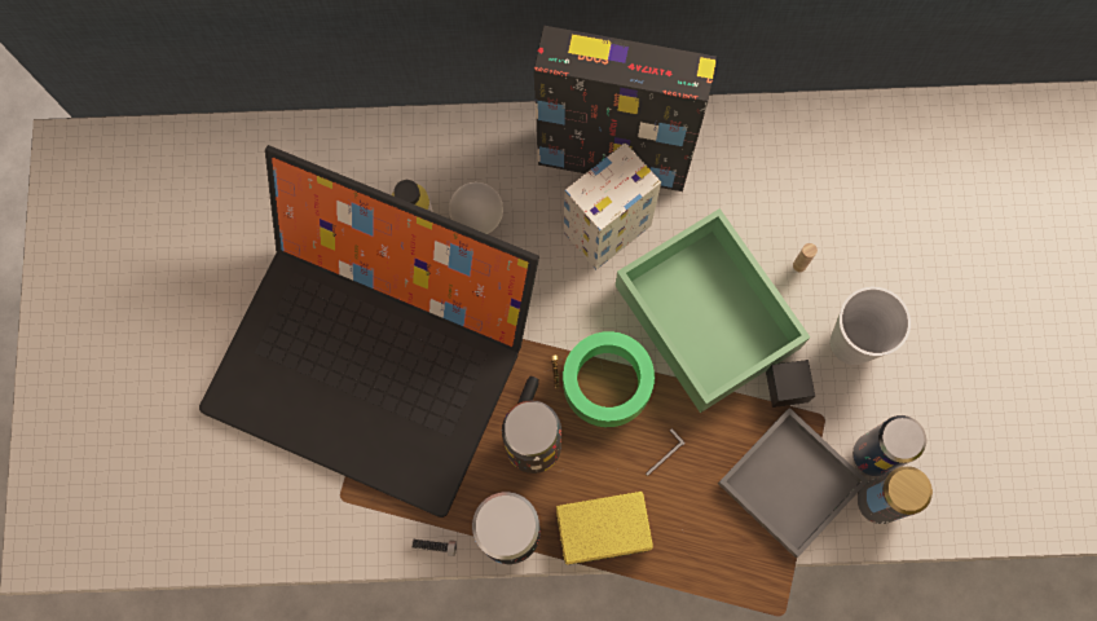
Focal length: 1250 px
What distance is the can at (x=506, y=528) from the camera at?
Its depth is about 1.38 m.
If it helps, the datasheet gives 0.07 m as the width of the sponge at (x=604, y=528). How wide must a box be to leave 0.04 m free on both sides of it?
That comes to 0.15 m.
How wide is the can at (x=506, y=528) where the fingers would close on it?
0.08 m wide.
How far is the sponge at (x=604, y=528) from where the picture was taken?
Depth: 1.5 m.
